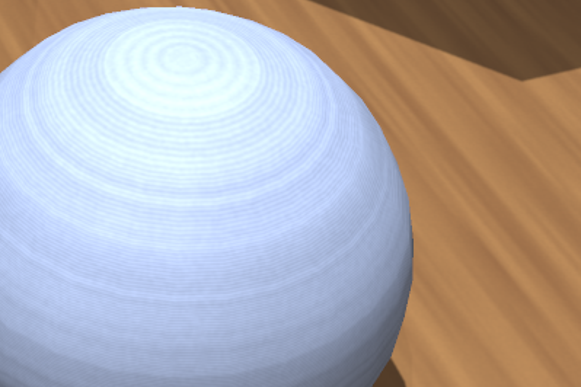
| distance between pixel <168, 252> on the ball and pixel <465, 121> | 0.125 meters. |
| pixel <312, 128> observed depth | 0.195 meters. |
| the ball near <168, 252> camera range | 0.184 meters. |
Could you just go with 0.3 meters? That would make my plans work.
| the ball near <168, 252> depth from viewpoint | 0.184 meters. |
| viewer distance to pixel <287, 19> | 0.315 meters. |
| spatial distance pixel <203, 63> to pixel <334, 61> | 0.115 meters. |
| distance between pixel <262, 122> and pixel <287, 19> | 0.127 meters. |
